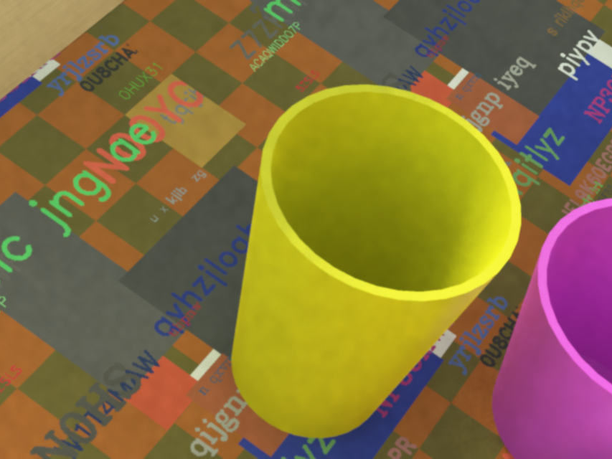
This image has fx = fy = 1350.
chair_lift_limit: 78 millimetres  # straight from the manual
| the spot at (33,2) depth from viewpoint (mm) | 580 |
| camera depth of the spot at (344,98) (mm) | 422 |
